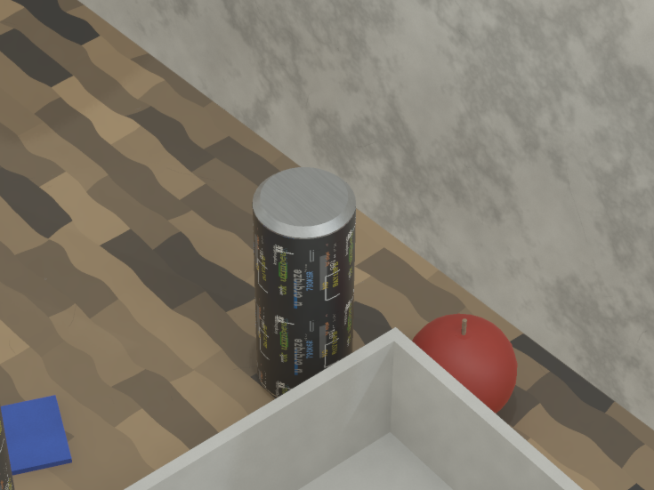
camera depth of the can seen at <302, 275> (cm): 98
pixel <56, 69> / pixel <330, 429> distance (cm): 39
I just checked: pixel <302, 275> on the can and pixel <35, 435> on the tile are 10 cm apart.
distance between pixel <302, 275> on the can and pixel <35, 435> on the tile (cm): 10
